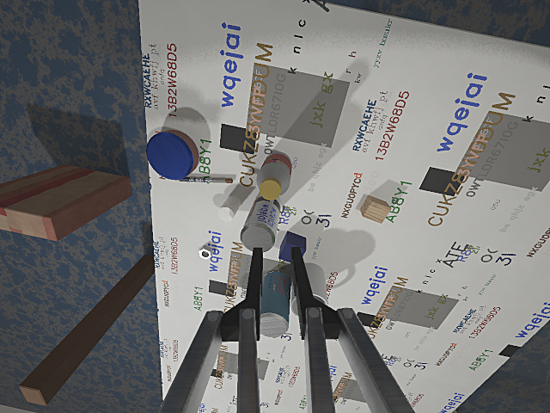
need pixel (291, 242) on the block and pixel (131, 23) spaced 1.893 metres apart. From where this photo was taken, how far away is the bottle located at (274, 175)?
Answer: 0.336 metres
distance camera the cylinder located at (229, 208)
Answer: 0.425 metres
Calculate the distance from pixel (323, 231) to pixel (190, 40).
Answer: 0.403 metres
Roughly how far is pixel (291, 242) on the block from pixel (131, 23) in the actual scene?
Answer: 1.414 metres
